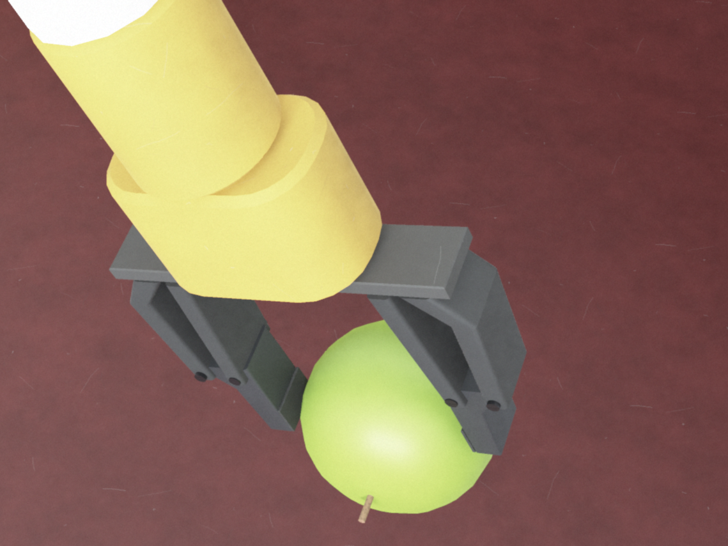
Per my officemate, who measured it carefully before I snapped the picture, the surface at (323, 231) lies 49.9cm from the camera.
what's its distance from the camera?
49.9cm
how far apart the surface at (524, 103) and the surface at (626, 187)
roughly 25.7cm
